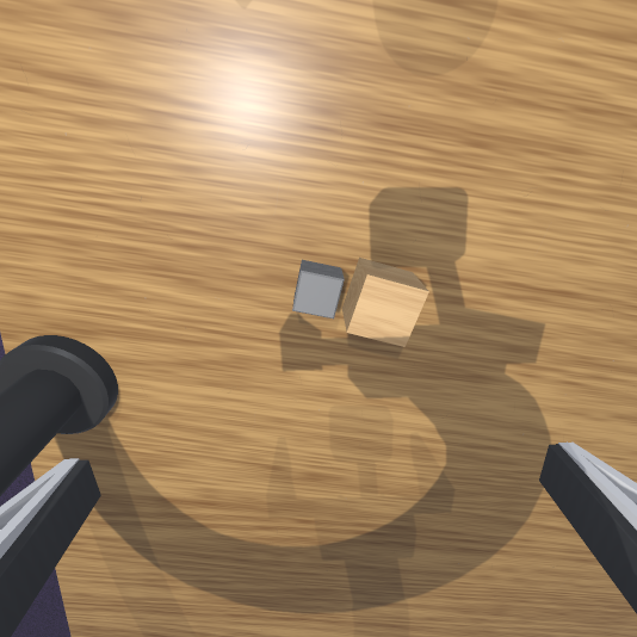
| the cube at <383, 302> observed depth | 9.6 in |
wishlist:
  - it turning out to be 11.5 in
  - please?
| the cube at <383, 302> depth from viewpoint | 9.6 in |
